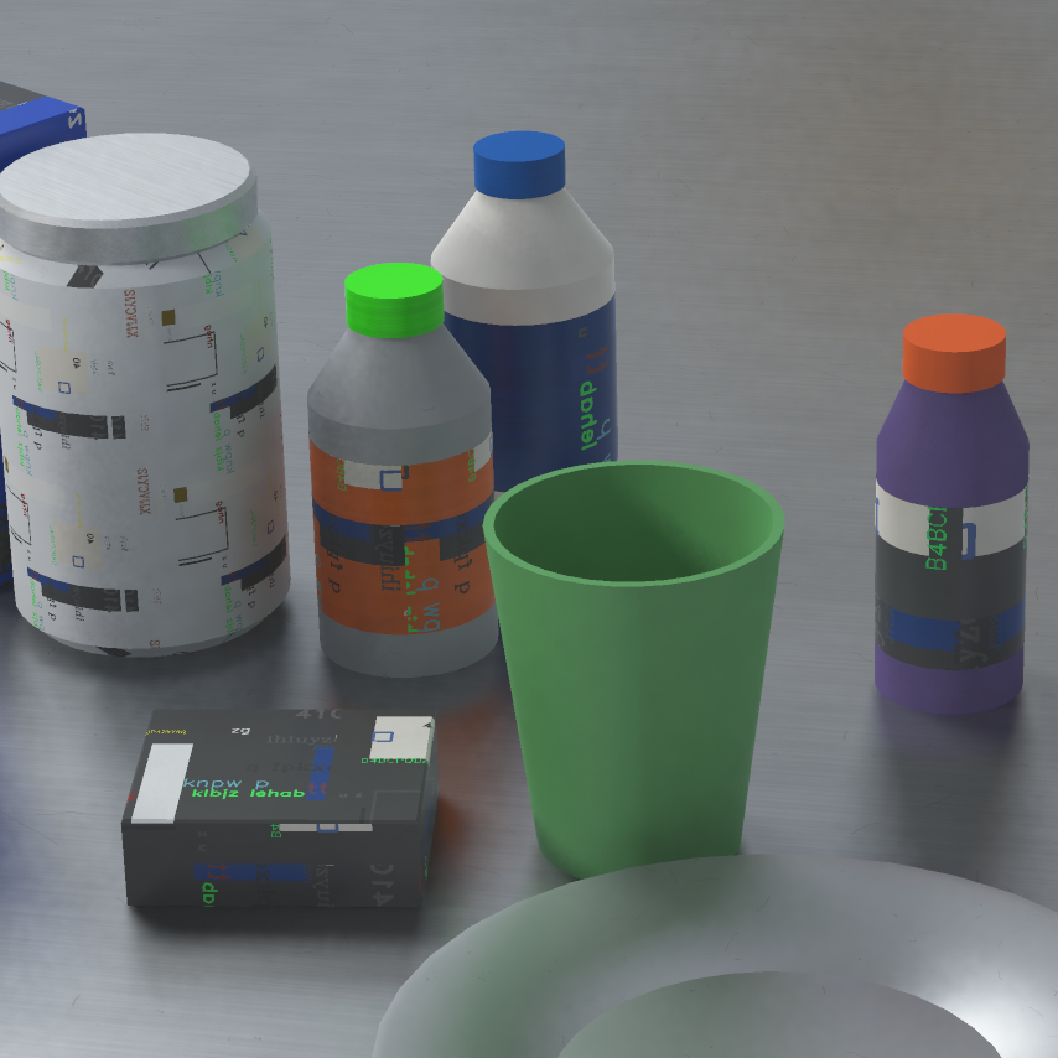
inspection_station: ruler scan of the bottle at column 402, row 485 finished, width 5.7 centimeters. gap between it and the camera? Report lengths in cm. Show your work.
Physical span = 5.7 cm (from the question)
Edges: (311, 474), (492, 466)
Apparent span = sqrt((492 - 311)**2 + (474 - 466)**2) = 181 px
Focal length ~ 4150 px
Distance from the camera = focal length * physical span / apparent span = 4150 * 5.7 / 181 = 130.7 cm
